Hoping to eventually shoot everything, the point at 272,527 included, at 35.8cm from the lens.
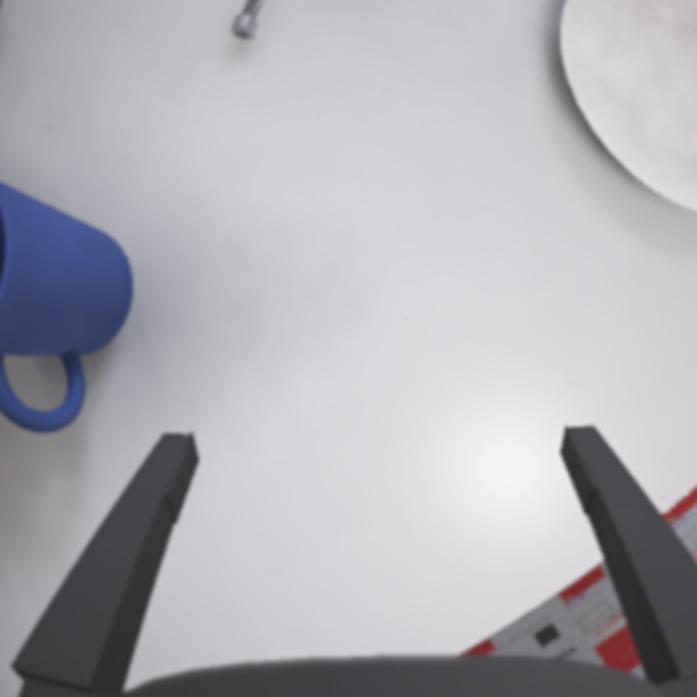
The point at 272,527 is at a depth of 27.8cm.
